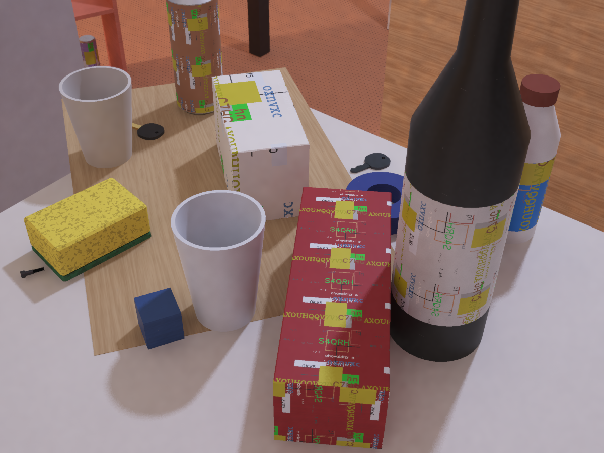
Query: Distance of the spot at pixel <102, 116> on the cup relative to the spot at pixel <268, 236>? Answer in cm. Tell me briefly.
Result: It's about 19.6 cm.
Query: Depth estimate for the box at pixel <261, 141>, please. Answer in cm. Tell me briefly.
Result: Roughly 66.1 cm from the viewpoint.
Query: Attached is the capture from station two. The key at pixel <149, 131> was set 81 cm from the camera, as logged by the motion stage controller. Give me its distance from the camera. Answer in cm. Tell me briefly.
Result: The camera is 81 cm from the key at pixel <149, 131>.
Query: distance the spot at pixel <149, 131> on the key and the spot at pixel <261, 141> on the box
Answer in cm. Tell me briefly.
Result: I get 19.8 cm.
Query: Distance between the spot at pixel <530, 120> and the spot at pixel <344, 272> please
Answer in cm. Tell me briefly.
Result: It comes to 19.9 cm.
